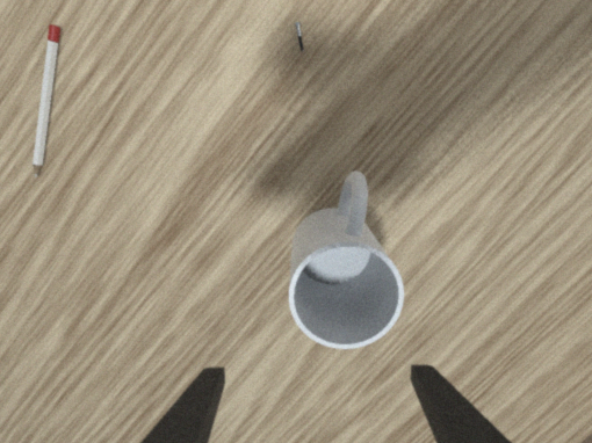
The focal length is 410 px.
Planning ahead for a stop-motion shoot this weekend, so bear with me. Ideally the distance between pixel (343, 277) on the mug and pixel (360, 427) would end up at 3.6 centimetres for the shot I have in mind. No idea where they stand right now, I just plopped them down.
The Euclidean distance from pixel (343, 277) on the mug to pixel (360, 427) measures 15.3 centimetres.
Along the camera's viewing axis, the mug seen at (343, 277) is 34.5 centimetres out.
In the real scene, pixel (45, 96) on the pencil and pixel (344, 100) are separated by 22.9 centimetres, point to point.
